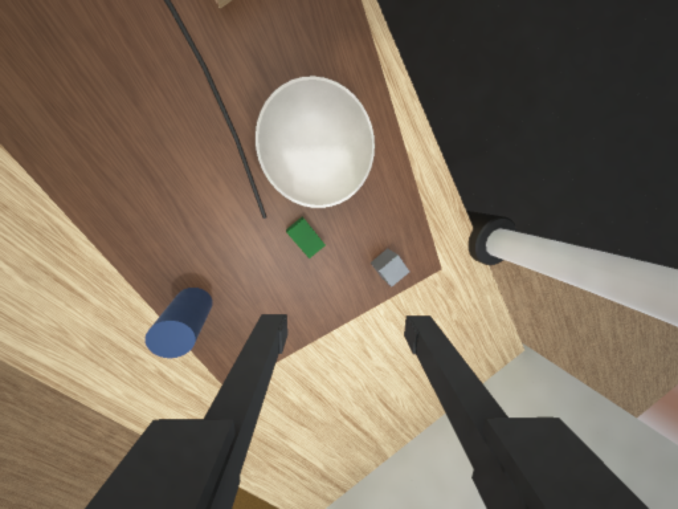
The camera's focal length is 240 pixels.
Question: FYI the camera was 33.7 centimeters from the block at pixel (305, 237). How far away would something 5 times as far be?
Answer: Going by the figure you gave, it's 168.5 centimeters.

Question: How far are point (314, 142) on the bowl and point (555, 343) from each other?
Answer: It comes to 267.2 centimeters.

